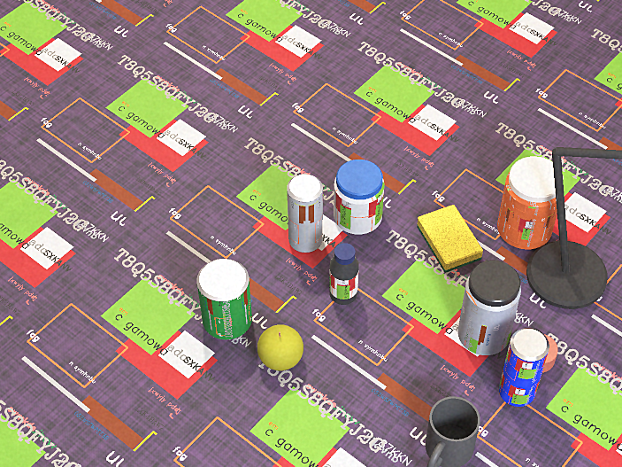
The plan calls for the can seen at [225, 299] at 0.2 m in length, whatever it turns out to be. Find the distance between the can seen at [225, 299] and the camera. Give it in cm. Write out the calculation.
True size ≈ 12.3 cm
Edges: (220, 258), (230, 338)
Size in pixels = sqrt((230 - 220)^2 + (338 - 258)^2) = 81 px
Focal length ≈ 1200 px
Depth = focal length * true size / size in pixels = 1200 * 12.3 / 81 = 182.2 cm
